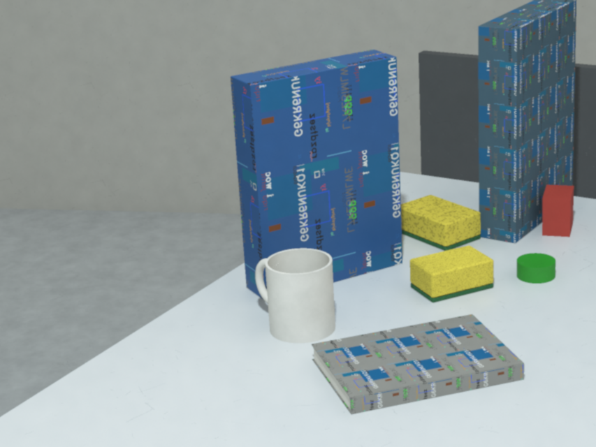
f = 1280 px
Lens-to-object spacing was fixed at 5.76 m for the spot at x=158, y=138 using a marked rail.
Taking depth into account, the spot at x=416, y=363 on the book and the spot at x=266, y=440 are 0.27 m apart.
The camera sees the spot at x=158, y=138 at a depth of 5.76 m.
